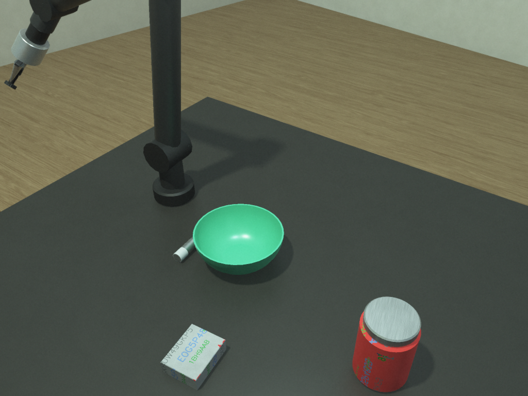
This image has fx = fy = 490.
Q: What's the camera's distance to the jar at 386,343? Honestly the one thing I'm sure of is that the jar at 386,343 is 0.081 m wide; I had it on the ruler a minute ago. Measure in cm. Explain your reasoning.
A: Actual size = 8.1 cm (given)
Endpoints: (357, 337), (415, 351)
Apparent size = sqrt((415 - 357)^2 + (351 - 337)^2) = 60 px
Distance = focal length * actual size / apparent size = 490 * 8.1 / 60 = 66.2 cm
